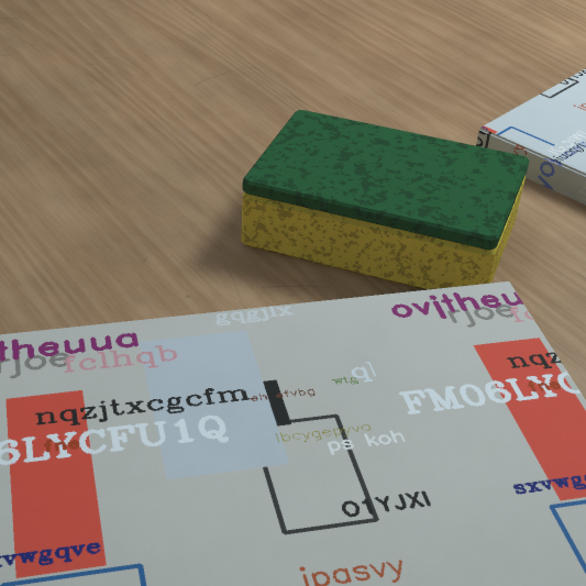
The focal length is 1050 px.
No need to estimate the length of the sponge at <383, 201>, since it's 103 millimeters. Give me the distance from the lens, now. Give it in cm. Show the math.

Physical size = 10.3 cm (given)
Opposite edges: (246, 175), (510, 230)
Size in the image = √((510 - 246)² + (230 - 175)²) = 270 px
Distance = focal length × physical size / size in the image = 1050 × 10.3 / 270 = 40.1 cm
